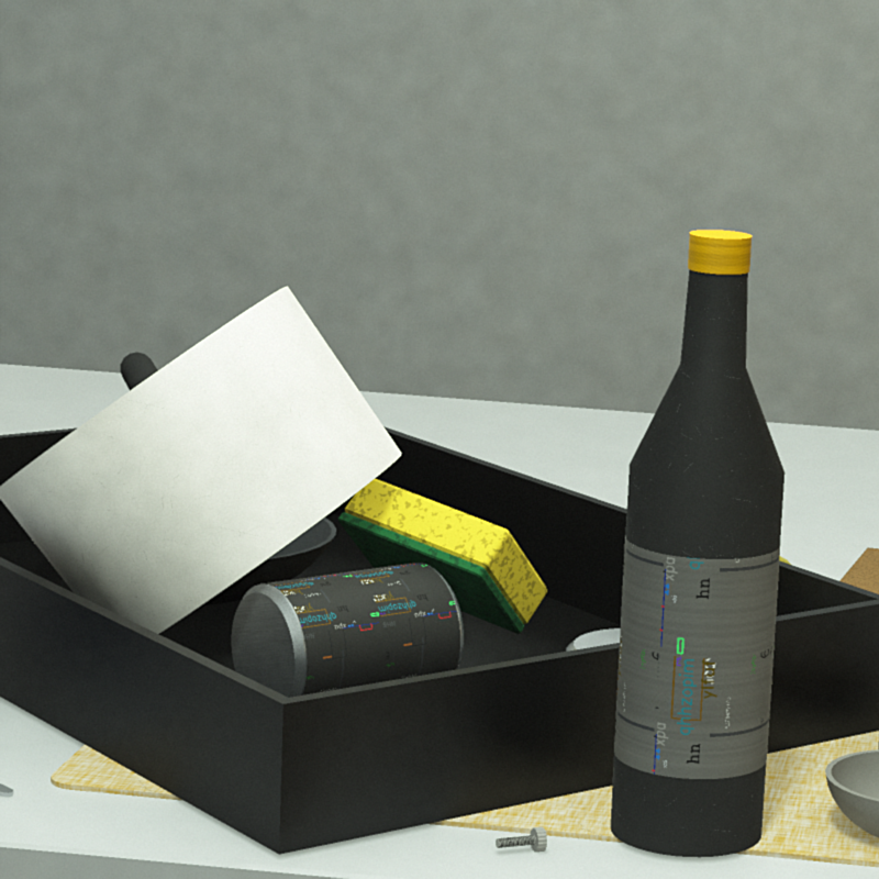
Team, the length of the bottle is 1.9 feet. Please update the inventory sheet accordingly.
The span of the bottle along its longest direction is 1.9 feet.
